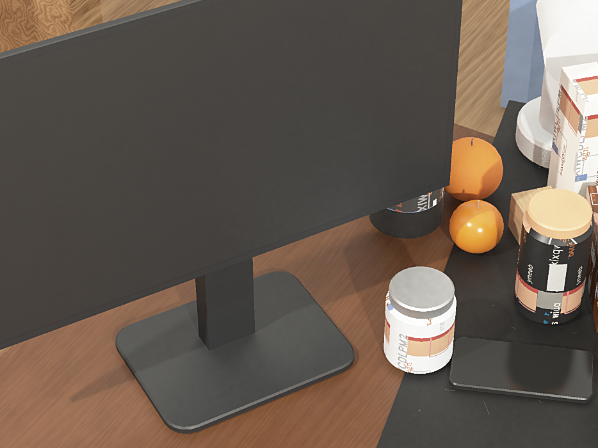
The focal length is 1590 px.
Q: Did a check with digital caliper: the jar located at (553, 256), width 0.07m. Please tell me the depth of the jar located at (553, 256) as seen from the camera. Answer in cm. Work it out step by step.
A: True span ≈ 7.0 cm (given)
Endpoints: (519, 252), (587, 260)
Span in the image = √((587 − 519)² + (260 − 252)²) = 68 px
Distance from the camera = focal length × true span ÷ span in the image = 1590 × 7.0 ÷ 68 = 163.7 cm
